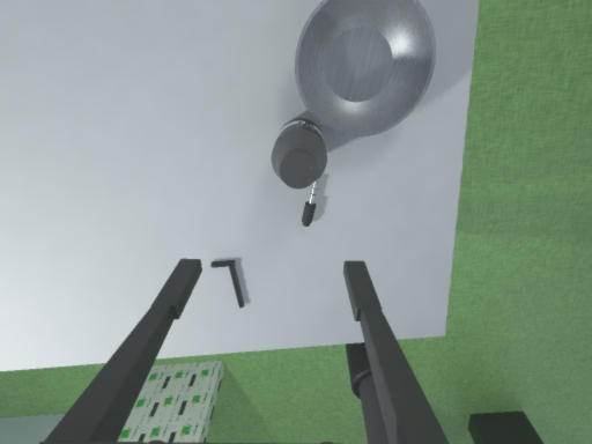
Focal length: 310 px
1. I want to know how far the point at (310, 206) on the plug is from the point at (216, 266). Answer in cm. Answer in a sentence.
The point at (310, 206) on the plug and the point at (216, 266) are 15.2 centimetres apart.
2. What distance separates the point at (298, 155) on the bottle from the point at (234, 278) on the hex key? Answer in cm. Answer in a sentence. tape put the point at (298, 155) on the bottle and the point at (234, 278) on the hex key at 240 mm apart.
A straight line from the point at (298, 155) on the bottle to the point at (234, 278) on the hex key would be 24 centimetres long.
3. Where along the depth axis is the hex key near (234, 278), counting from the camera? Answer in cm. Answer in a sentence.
In camera coordinates, the hex key near (234, 278) has a depth of 42.2 centimetres.
